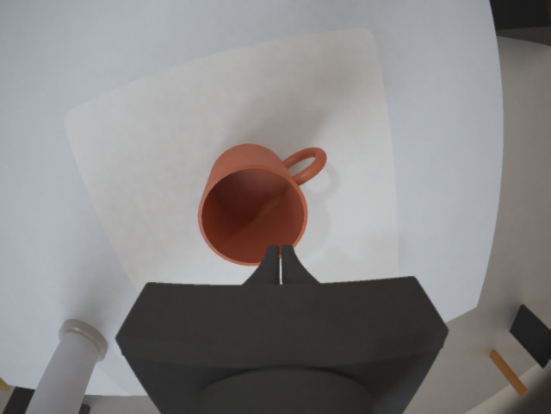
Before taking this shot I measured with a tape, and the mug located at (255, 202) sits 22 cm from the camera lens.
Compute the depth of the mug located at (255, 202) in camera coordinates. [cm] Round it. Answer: Depth: 22 cm.
